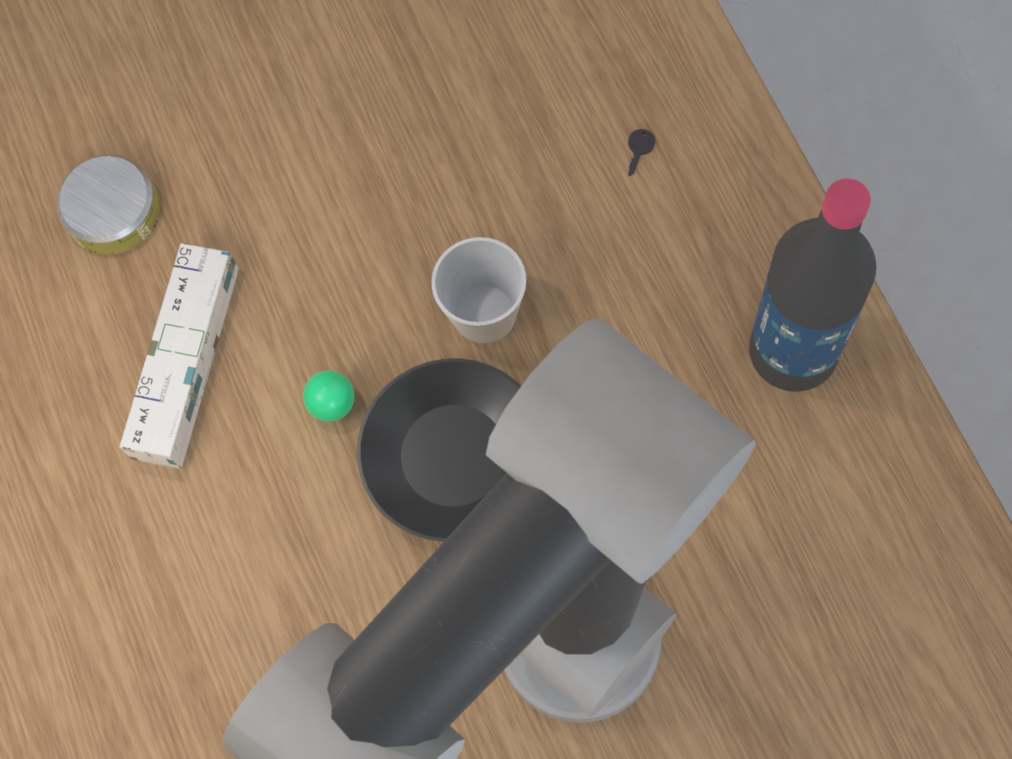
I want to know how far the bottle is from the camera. 1155 mm
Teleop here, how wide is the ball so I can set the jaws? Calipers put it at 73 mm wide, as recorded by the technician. 73 mm
